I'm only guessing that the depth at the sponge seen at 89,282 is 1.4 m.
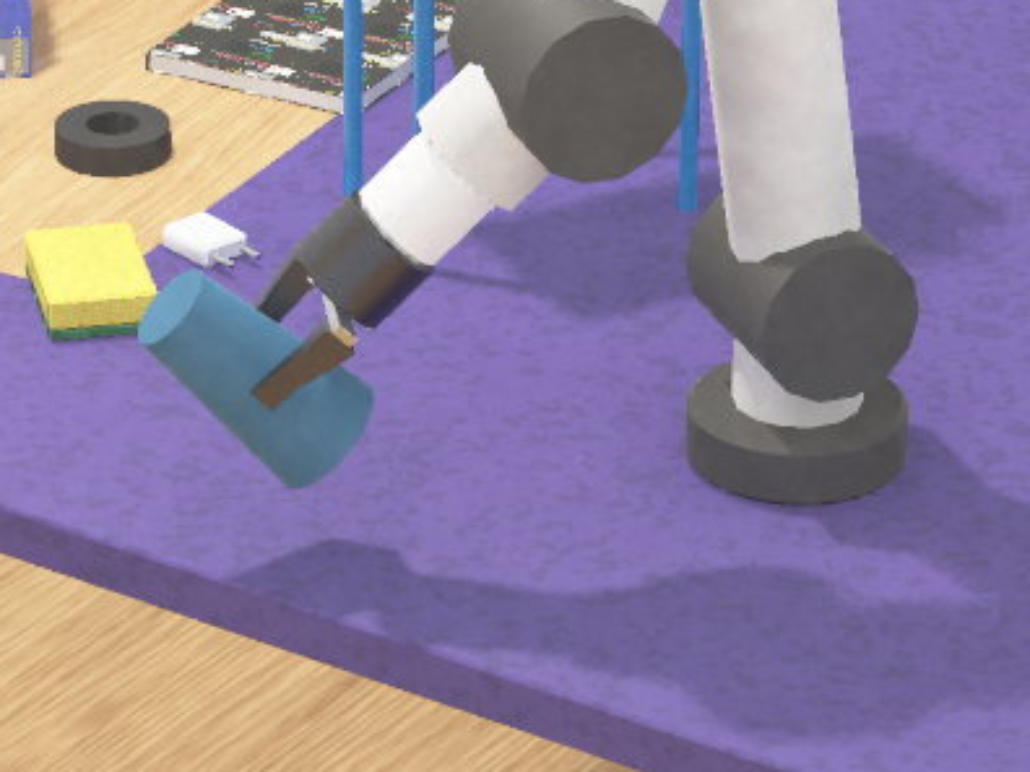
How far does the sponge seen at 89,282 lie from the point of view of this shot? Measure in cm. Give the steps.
True size ≈ 6.4 cm
Opposite edges: (33, 286), (150, 276)
Size in the image = sqrt((150 - 33)^2 + (286 - 276)^2) = 117 px
Focal length ≈ 5760 px
Depth = focal length * true size / size in the image = 5760 * 6.4 / 117 = 315.1 cm
